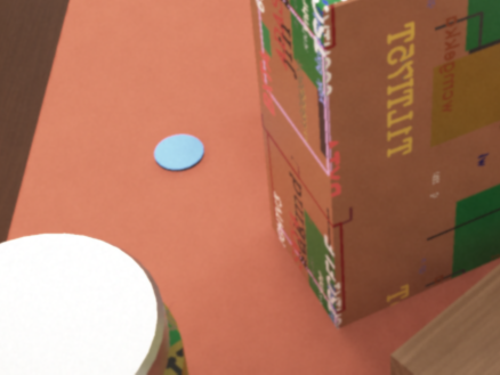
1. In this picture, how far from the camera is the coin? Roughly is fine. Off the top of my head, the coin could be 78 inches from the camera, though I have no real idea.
Roughly 21 inches
